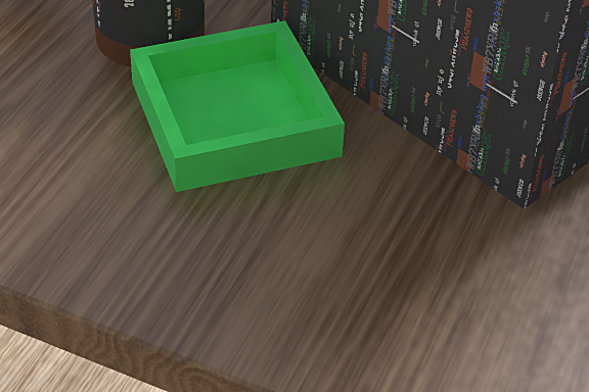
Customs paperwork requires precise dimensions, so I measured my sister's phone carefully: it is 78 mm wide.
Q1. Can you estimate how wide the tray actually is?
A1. That'd be about 92 mm.

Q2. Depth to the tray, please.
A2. It's 676 mm away.

